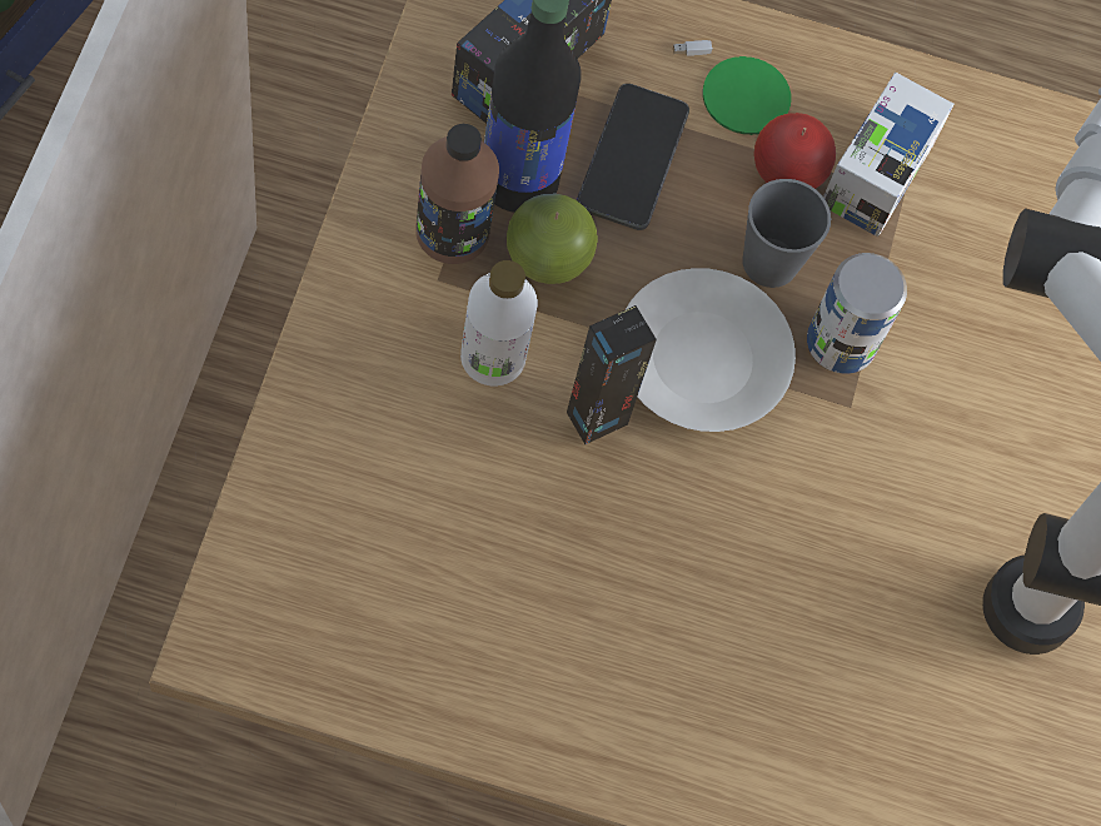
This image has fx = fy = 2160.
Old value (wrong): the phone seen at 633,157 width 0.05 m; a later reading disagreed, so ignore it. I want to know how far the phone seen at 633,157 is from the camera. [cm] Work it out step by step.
Actual size ≈ 7.2 cm
Endpoints: (598, 143), (668, 169)
Apparent size = √((668 - 598)² + (169 - 143)²) = 75 px
Distance from the camera = focal length × actual size / apparent size = 2160 × 7.2 / 75 = 207.4 cm
